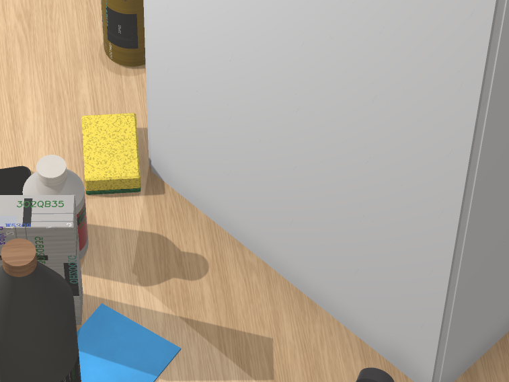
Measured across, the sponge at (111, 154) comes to 6 centimetres.
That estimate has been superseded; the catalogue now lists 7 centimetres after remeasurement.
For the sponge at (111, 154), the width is 7 centimetres.
